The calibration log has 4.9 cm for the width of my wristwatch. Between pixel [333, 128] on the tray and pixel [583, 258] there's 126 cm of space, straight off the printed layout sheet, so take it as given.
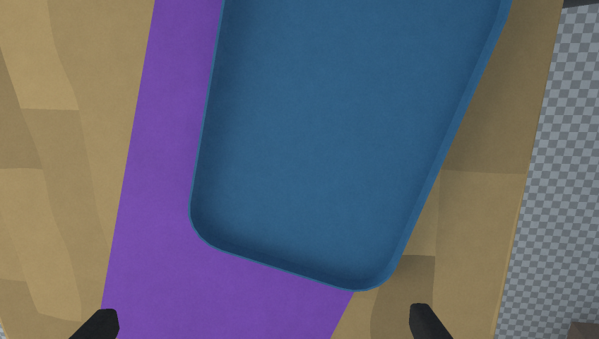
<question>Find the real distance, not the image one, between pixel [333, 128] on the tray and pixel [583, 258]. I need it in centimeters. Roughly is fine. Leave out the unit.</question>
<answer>126</answer>
